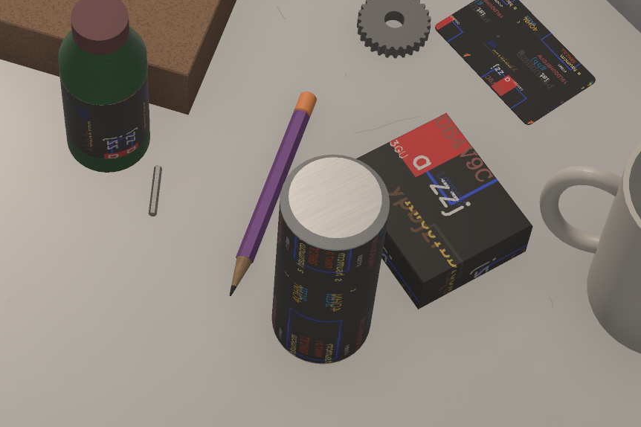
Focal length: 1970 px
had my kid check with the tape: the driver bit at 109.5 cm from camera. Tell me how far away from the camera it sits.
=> 109.5 cm
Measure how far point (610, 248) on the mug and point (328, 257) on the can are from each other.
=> 16.6 cm
